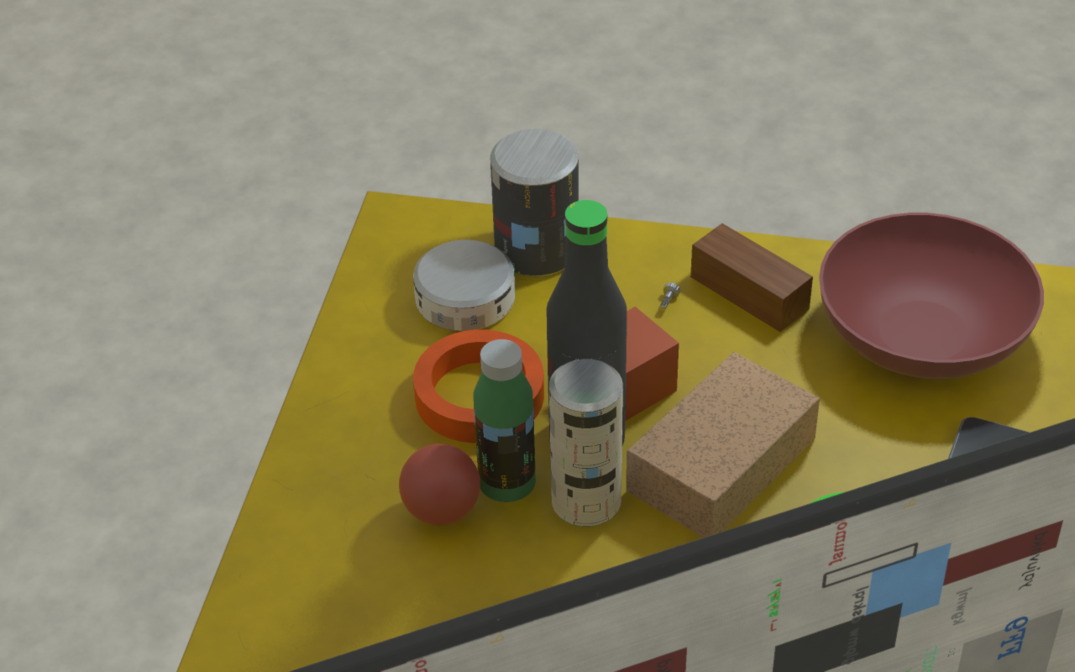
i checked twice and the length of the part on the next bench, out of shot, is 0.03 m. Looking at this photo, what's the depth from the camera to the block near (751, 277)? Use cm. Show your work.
Real size: about 11.0 cm
Edge pixels: (695, 243), (806, 310)
Size in pixels = sqrt((806 - 695)^2 + (310 - 243)^2) = 130 px
Focal length: about 1910 px
Distance = focal length * real size / size in pixels = 1910 * 11.0 / 130 = 161.6 cm
